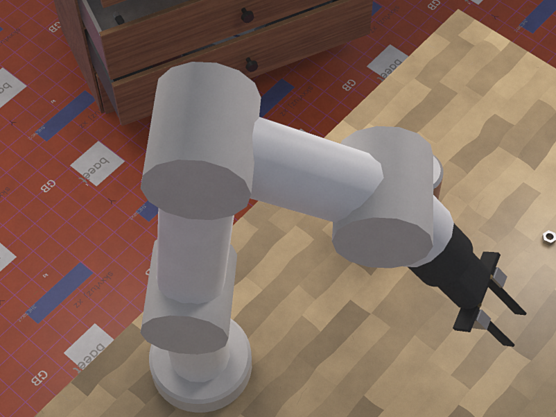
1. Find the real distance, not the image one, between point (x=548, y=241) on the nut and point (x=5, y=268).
roughly 1.375 meters
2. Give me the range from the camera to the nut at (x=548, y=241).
roughly 1.485 meters
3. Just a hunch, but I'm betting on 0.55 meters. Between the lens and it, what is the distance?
roughly 1.485 meters
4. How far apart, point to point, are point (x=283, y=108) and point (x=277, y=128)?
roughly 1.702 meters
